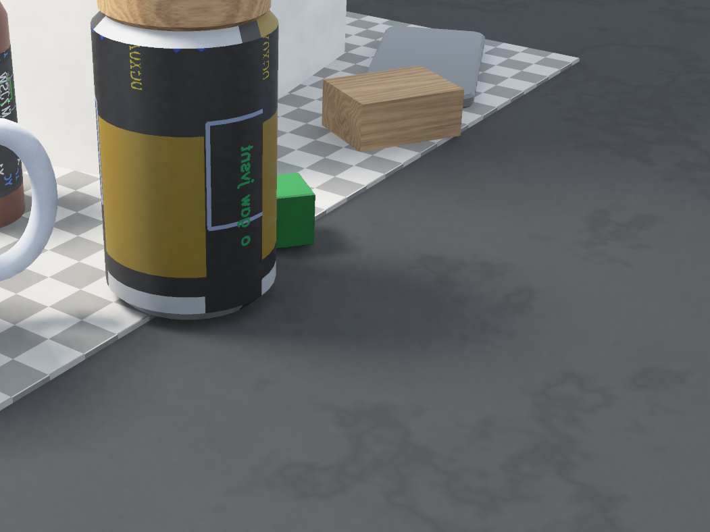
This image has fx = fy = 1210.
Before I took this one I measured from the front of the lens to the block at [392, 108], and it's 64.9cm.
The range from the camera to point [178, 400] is 43.5cm.
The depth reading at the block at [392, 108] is 64.9cm.
